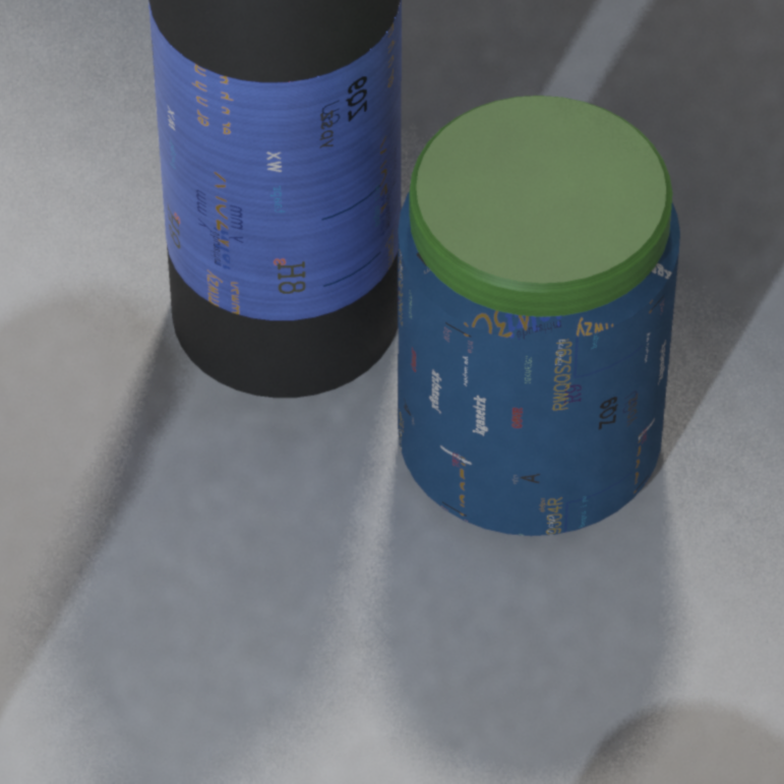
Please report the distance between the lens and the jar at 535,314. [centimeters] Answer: 110.2 cm
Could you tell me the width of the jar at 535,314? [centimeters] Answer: 8.3 cm
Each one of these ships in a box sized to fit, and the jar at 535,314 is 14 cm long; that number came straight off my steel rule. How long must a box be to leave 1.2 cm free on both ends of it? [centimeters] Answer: 16.4 cm
